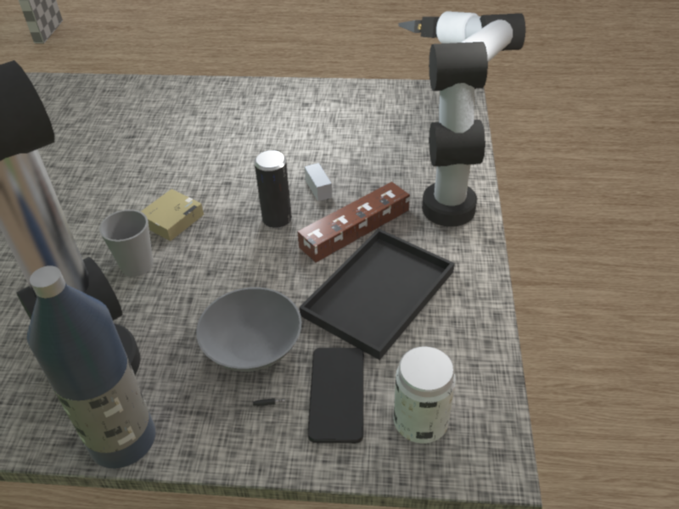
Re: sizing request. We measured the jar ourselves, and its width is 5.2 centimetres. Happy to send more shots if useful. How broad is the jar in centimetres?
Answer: 5.2 centimetres
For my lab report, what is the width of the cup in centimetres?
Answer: Approximately 5 centimetres
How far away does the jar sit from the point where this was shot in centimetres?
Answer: Approximately 59.7 centimetres
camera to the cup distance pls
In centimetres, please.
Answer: Approximately 78.8 centimetres
